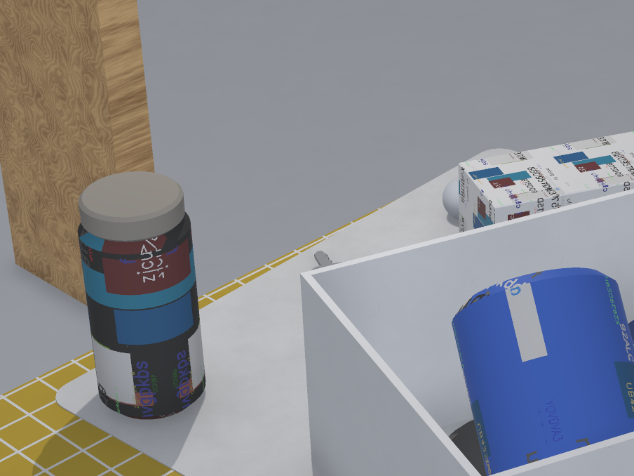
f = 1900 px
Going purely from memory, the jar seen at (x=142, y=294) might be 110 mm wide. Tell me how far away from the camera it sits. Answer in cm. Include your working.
True size ≈ 5.9 cm
Opposite edges: (87, 300), (197, 289)
Size in the image = √((197 - 87)² + (300 - 289)²) = 111 px
Distance from the camera = focal length · true size / size in the image = 1900 · 5.9 / 111 = 101.0 cm
